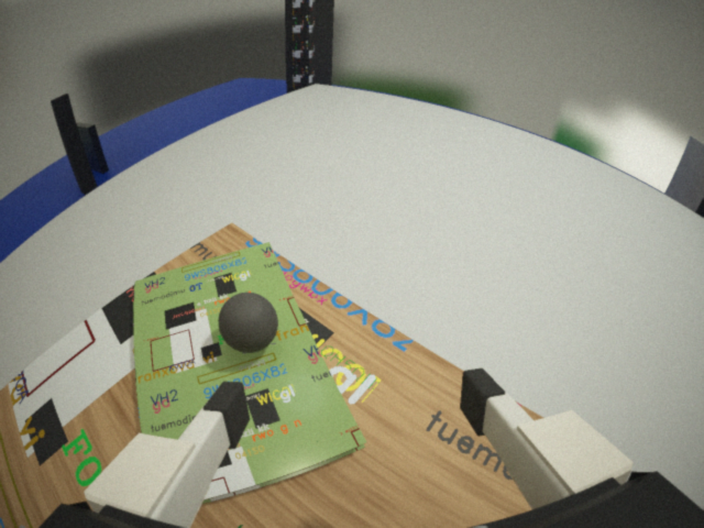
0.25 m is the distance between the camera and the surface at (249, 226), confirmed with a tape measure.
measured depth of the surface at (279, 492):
0.116 m
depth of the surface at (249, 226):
0.25 m
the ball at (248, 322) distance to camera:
0.139 m
